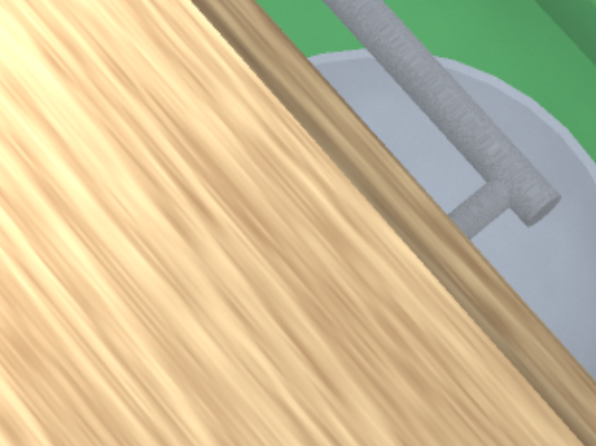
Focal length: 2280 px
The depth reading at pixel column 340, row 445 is 448 mm.
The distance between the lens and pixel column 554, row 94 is 738 mm.
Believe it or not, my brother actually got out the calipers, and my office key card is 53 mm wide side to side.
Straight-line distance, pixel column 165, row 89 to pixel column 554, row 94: 290 mm.
